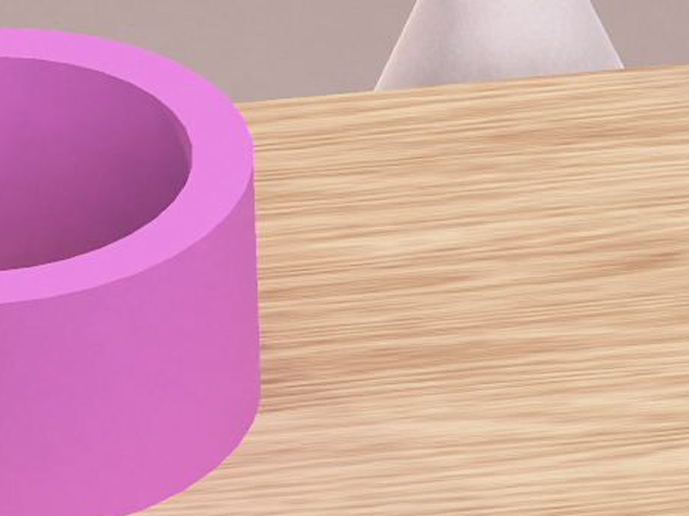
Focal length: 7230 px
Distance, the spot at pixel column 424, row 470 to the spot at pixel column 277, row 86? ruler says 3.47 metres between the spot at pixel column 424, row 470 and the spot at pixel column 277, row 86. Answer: 3.47 metres.
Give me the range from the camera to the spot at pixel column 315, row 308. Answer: 1.81 metres.
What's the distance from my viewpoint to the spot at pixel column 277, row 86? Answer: 5.21 metres.
